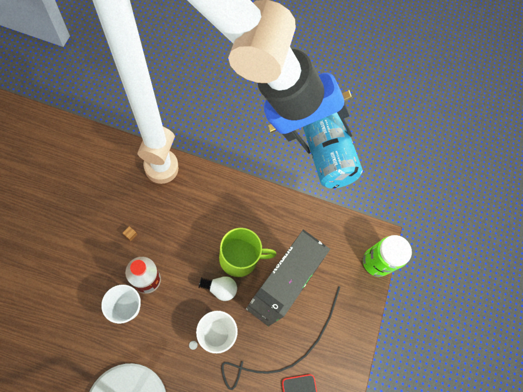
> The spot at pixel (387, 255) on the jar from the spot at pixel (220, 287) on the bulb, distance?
0.363 meters.
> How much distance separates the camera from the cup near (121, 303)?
1.004 meters.
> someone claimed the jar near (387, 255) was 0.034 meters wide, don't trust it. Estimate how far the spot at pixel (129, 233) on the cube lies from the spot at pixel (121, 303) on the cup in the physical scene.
0.155 meters.
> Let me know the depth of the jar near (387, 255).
0.979 meters.
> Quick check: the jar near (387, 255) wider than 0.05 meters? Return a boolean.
True
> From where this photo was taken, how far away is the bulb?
0.994 meters.
